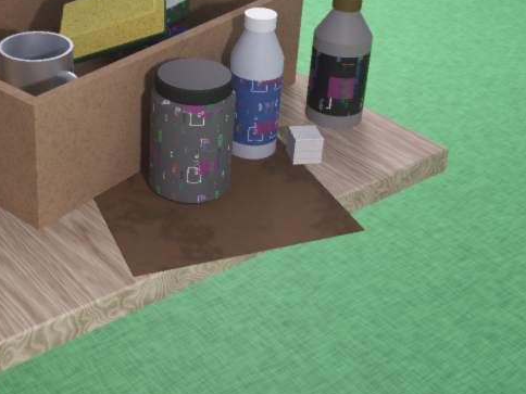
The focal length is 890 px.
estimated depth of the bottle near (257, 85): 84.7 cm.
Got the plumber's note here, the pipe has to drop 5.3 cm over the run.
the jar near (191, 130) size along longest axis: 13 cm.
